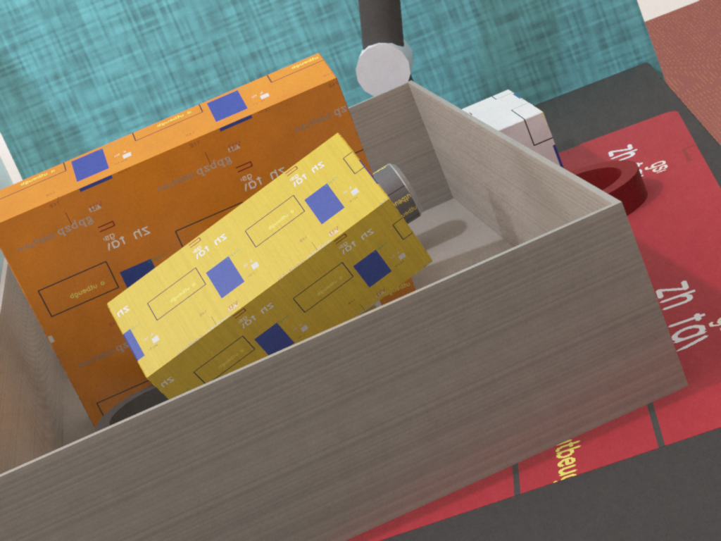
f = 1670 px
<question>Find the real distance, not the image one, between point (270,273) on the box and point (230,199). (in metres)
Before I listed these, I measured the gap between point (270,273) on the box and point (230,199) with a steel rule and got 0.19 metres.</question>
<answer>0.19 metres.</answer>
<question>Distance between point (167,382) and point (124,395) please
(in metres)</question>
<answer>Around 0.226 metres.</answer>
